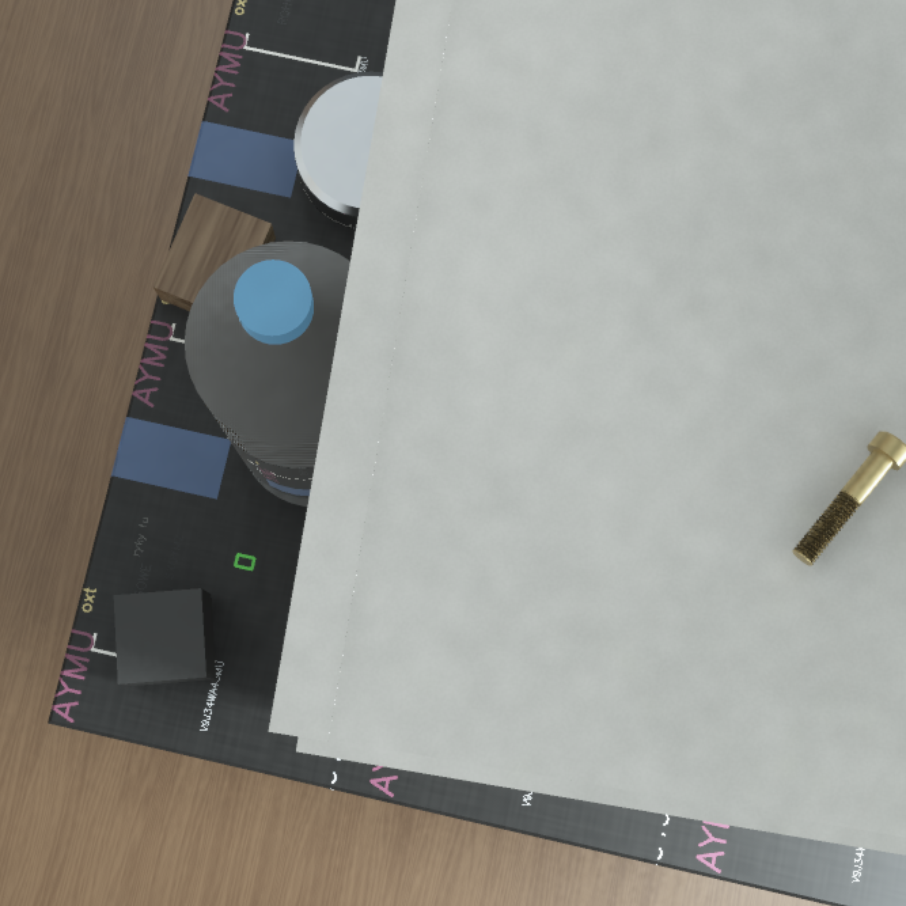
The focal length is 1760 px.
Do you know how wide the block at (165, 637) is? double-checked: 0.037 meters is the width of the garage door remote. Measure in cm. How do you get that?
Distance ~ 91.7 cm
Edge pixels: (116, 640), (212, 634)
Apparent size = sqrt((212 - 116)**2 + (640 - 634)**2) = 96 px
True size = distance * apparent size / focal length = 91.7 * 96 / 1760 = 5.0 cm
